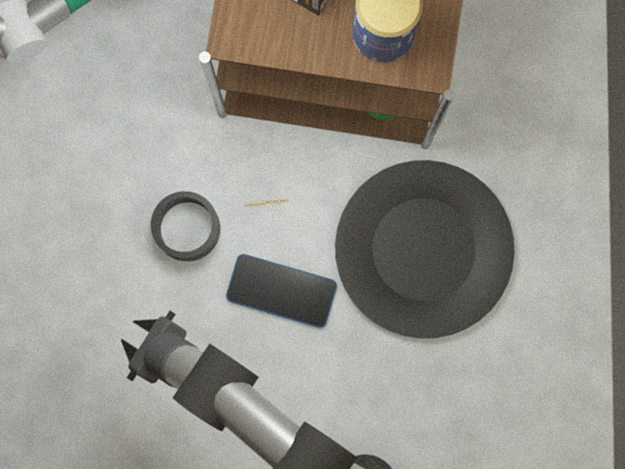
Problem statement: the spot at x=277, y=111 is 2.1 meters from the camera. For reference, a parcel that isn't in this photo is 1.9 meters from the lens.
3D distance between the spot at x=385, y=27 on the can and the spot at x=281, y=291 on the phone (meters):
0.61
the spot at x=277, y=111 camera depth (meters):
2.1
